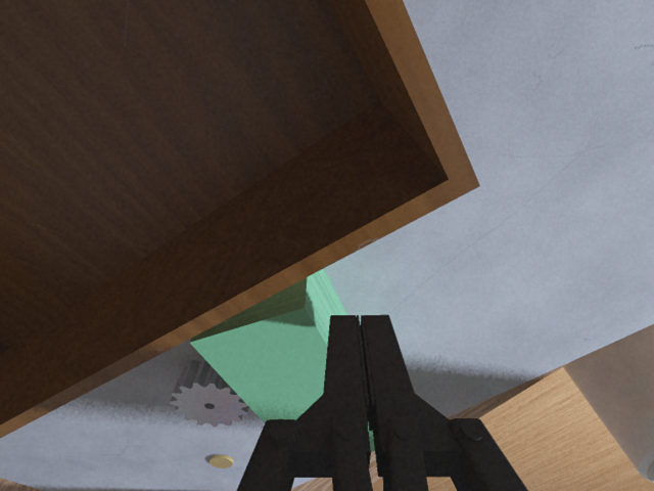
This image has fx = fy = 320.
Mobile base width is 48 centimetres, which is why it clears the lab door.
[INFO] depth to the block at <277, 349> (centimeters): 12.1
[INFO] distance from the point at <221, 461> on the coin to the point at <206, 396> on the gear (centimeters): 11.3
